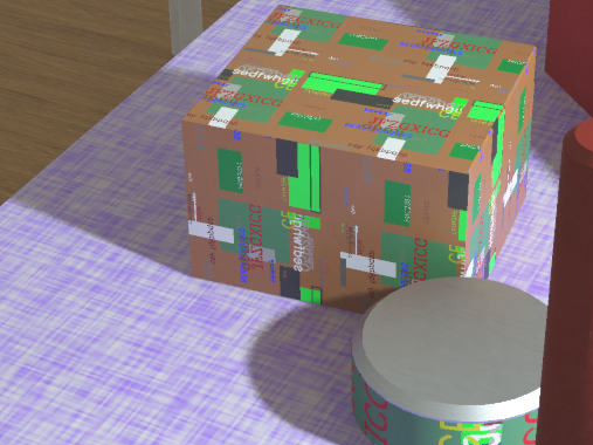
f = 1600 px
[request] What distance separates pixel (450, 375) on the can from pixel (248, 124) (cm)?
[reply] Approximately 13.5 centimeters.
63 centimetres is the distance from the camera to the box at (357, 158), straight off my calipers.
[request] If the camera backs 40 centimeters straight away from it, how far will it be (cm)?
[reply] 103 centimeters.
